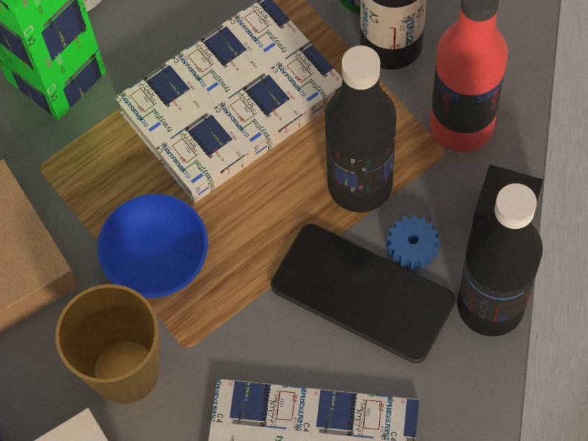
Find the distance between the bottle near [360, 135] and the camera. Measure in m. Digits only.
1.25

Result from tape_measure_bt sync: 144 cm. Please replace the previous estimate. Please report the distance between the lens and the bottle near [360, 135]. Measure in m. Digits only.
1.44

